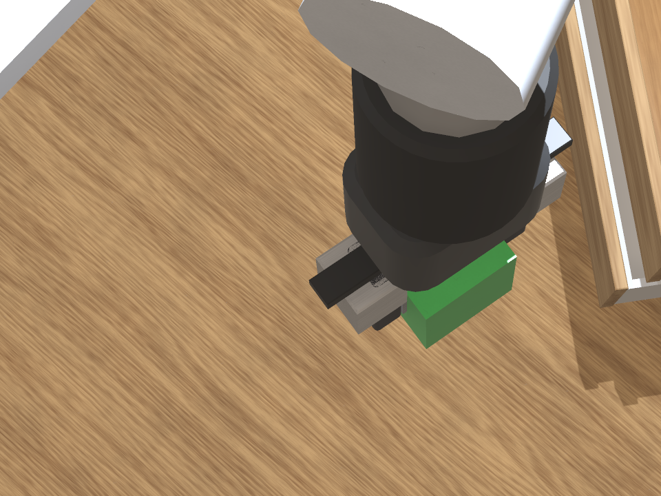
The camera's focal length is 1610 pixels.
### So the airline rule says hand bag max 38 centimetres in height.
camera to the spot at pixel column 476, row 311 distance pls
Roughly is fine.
about 68 centimetres

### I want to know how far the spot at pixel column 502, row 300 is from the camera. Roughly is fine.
about 174 centimetres

